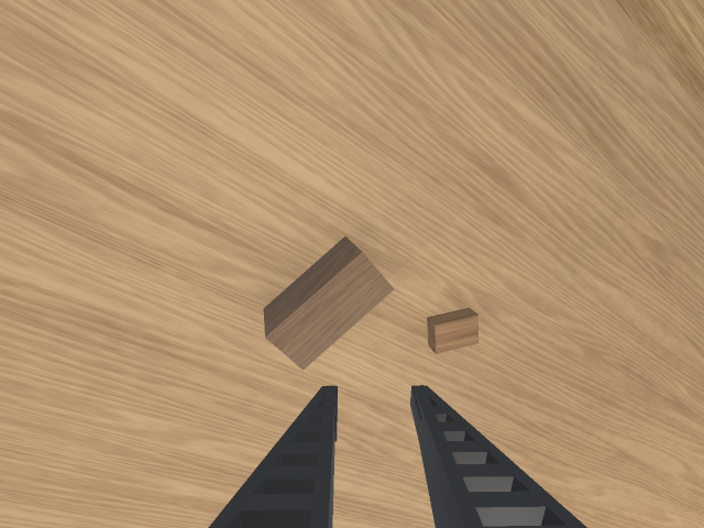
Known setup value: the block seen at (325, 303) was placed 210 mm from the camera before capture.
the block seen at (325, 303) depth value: 210 mm
